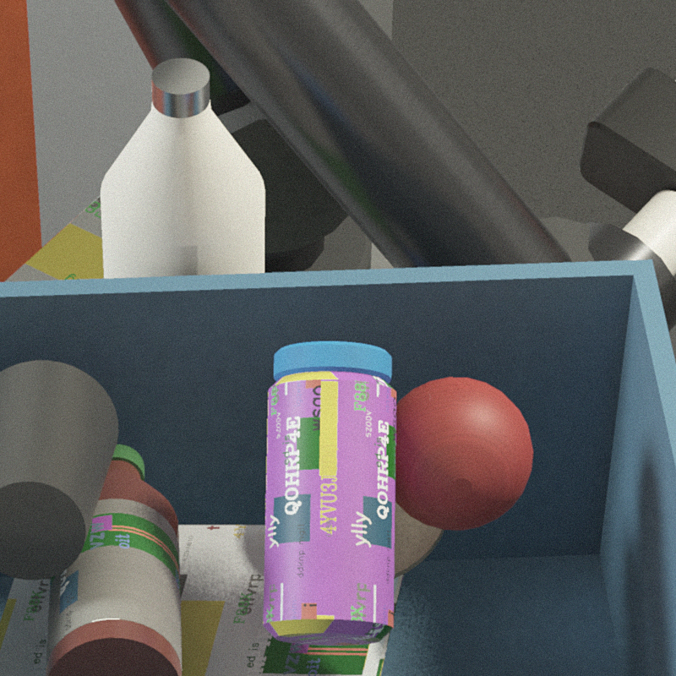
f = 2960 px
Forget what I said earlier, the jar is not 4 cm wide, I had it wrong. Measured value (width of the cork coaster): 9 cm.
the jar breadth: 6 cm.
